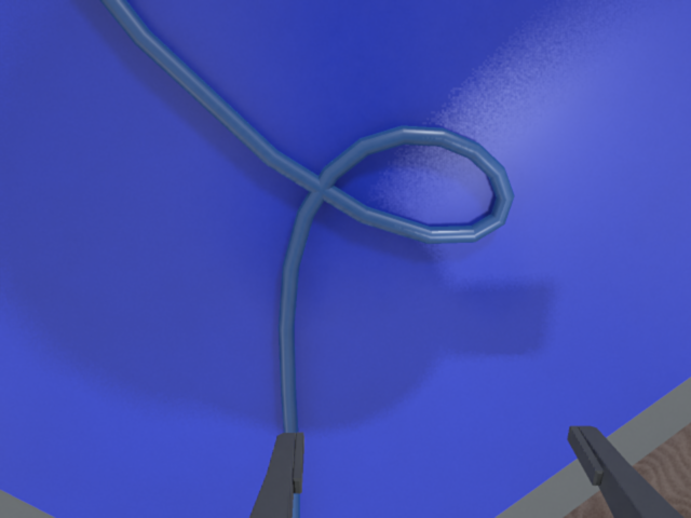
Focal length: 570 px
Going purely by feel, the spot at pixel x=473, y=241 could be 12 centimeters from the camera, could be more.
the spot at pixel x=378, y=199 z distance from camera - 13.7 centimeters.
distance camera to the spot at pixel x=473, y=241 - 13.9 centimeters.
